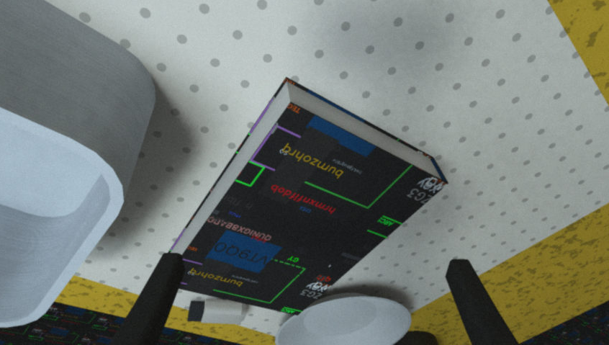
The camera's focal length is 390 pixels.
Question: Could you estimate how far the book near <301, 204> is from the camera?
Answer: about 259 millimeters

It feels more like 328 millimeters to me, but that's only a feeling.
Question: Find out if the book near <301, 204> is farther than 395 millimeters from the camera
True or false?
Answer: false

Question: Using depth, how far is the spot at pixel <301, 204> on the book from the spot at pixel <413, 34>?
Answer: about 124 millimeters

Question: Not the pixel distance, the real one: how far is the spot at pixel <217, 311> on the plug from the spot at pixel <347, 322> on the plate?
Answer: about 150 millimeters

